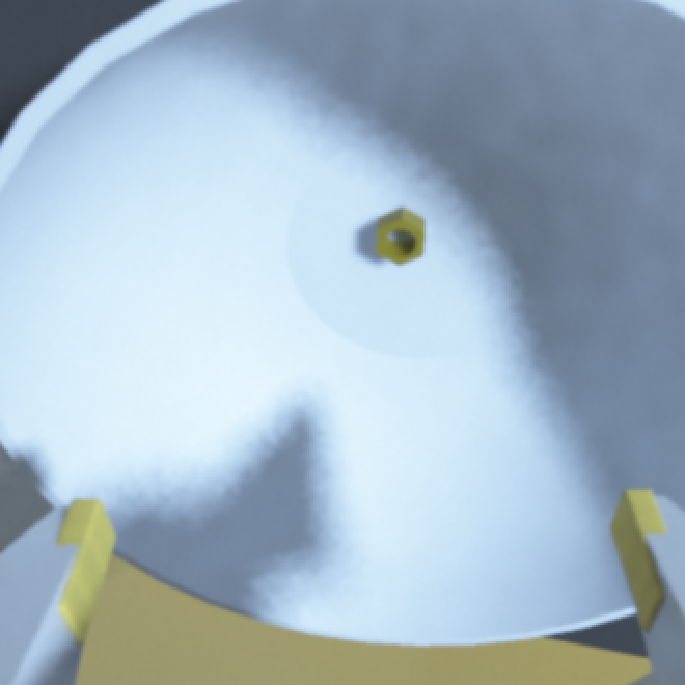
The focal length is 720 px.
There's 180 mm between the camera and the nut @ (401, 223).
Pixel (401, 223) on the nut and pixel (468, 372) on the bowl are 58 mm apart.
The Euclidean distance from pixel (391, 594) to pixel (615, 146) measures 136 mm.
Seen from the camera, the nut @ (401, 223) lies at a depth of 180 mm.
